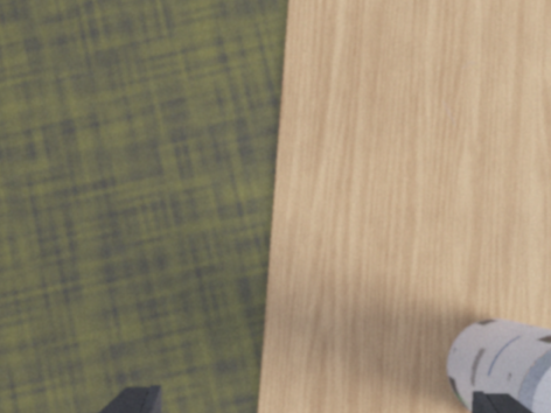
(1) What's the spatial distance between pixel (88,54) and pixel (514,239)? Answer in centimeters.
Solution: 26.3
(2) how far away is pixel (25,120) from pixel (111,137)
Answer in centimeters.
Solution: 5.1
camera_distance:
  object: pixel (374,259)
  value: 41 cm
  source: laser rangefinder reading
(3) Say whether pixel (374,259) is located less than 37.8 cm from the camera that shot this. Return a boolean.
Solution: false
